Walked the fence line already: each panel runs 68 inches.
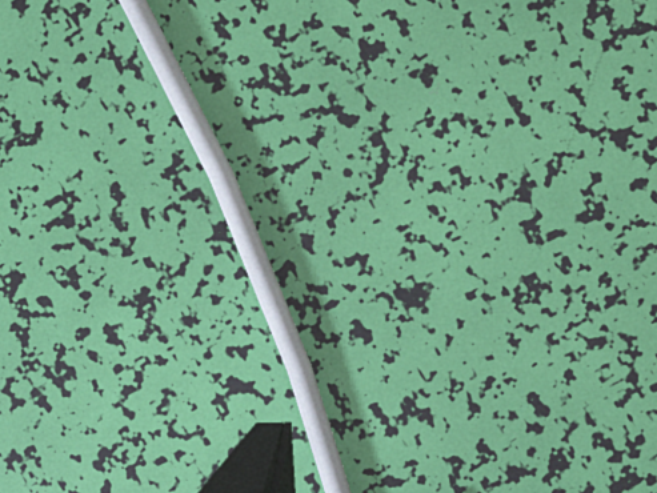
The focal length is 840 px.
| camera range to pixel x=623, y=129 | 8 inches |
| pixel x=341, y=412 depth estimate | 8.2 inches |
